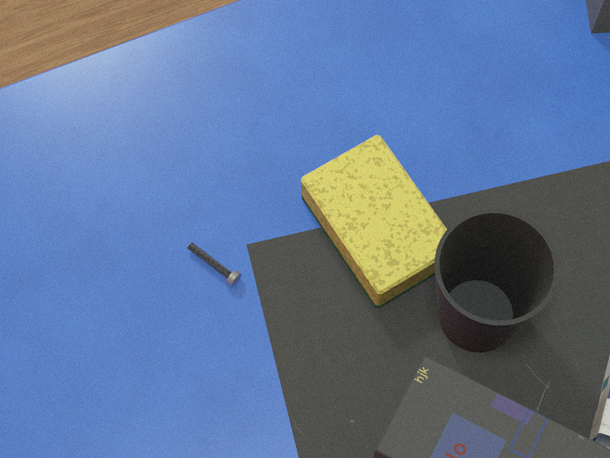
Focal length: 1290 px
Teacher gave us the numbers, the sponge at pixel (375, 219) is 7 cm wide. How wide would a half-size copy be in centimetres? 3.5 cm
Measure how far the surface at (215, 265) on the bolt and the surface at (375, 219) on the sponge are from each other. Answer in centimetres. 11.5 cm
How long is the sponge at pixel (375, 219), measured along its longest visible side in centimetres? 10.4 cm
